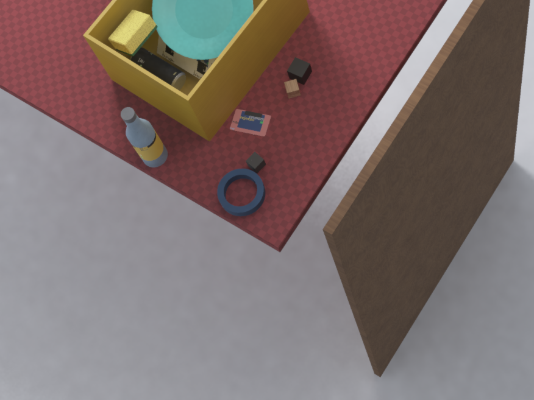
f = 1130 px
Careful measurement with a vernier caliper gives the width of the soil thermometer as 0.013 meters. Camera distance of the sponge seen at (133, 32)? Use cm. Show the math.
Actual size ≈ 6.8 cm
Edge pixels: (121, 23), (144, 42)
Size in pixels = √((144 − 121)² + (42 − 23)²) = 30 px
Depth = focal length × actual size / size in pixels = 1130 × 6.8 / 30 = 256.1 cm
